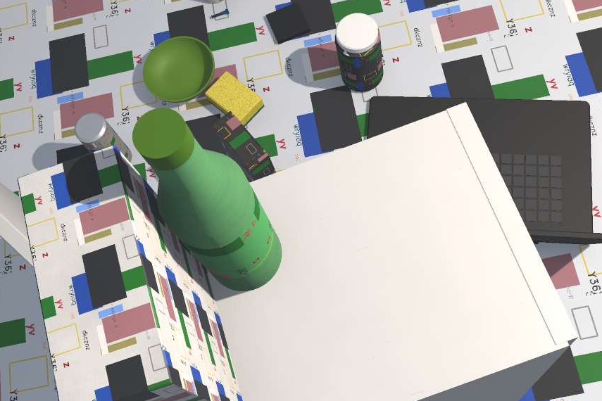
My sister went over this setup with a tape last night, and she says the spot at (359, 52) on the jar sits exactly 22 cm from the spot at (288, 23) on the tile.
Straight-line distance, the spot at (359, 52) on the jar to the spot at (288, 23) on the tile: 22 cm.
